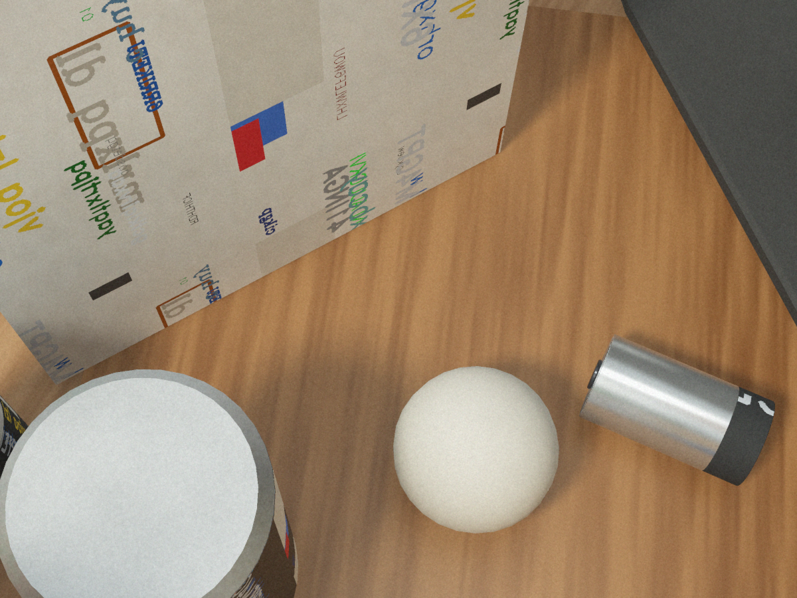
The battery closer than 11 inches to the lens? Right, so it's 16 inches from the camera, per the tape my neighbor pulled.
No
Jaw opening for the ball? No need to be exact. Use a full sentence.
The span of the ball from edge to edge is 2 inches.
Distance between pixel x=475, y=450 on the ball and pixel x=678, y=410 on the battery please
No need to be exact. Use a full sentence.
Taking depth into account, pixel x=475, y=450 on the ball and pixel x=678, y=410 on the battery are 3 inches apart.
